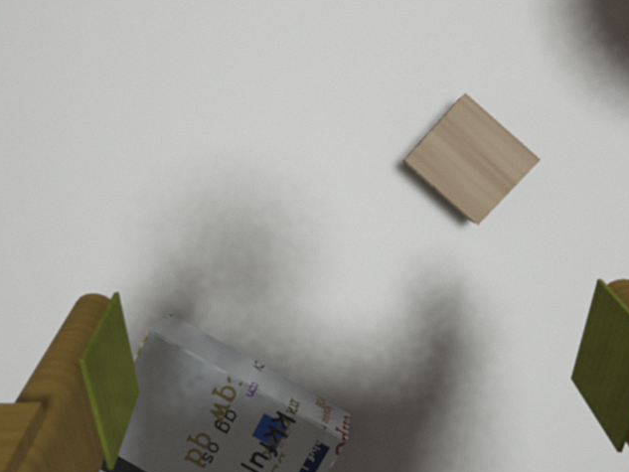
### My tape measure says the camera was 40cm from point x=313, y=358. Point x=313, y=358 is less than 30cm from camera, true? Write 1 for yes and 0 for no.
0

